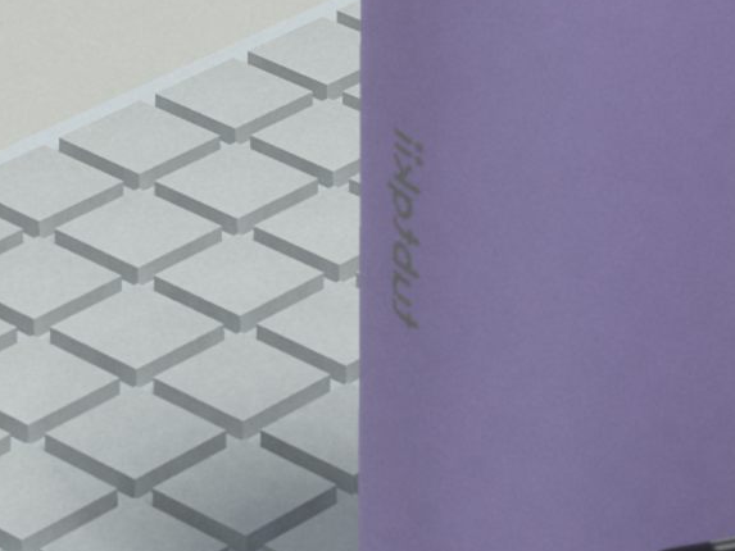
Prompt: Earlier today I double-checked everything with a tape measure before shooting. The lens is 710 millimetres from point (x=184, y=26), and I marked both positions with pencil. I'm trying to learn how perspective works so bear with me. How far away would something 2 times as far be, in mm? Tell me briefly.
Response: That would be 1420 millimetres.

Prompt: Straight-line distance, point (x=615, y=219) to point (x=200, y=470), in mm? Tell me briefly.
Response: I get 133 millimetres.

